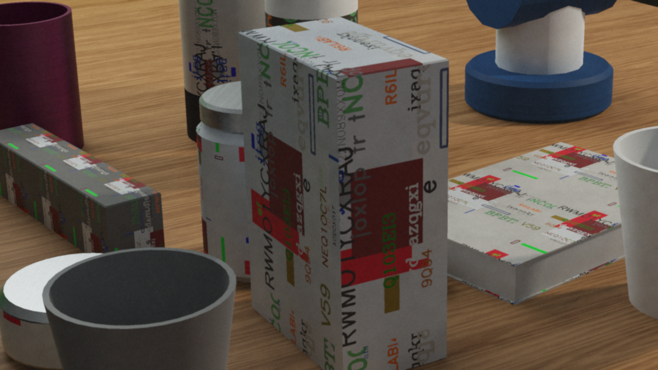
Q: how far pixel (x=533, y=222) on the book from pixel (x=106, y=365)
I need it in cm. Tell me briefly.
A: It comes to 33.2cm.
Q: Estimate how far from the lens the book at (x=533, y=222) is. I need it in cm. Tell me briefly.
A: The depth is 79.2cm.
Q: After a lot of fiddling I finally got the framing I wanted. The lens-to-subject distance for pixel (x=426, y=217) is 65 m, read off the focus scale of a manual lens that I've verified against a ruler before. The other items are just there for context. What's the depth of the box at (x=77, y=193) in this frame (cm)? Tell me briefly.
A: About 81.4cm.
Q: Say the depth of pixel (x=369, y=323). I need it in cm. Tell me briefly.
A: Its depth is about 65.2cm.
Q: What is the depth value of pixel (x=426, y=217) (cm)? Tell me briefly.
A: That 65 m doesn't fit this picture. I'd estimate 64.9cm.
